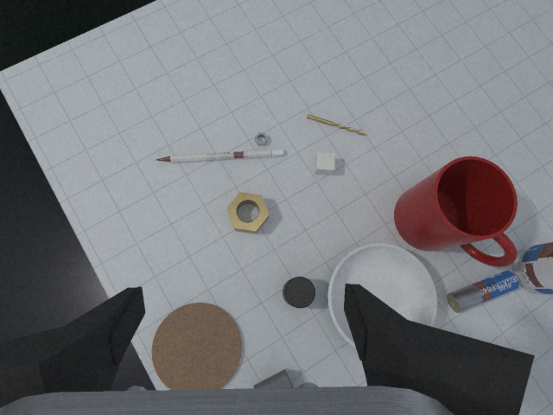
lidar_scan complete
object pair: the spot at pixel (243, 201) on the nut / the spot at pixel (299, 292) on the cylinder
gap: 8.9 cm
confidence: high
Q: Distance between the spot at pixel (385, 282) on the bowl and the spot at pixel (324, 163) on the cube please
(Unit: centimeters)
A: The Euclidean distance from the spot at pixel (385, 282) on the bowl to the spot at pixel (324, 163) on the cube measures 11.5 cm.
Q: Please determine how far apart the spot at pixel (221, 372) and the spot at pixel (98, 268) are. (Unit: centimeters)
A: Measured in 3D, the distance from the spot at pixel (221, 372) to the spot at pixel (98, 268) is 13.3 cm.
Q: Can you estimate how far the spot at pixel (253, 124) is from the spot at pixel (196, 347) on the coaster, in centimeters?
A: The vector from the spot at pixel (196, 347) on the coaster to the spot at pixel (253, 124) has a length of 20.1 cm.
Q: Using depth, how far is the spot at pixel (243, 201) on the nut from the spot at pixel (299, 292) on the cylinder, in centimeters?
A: Going straight from the spot at pixel (243, 201) on the nut to the spot at pixel (299, 292) on the cylinder covers 8.9 cm.
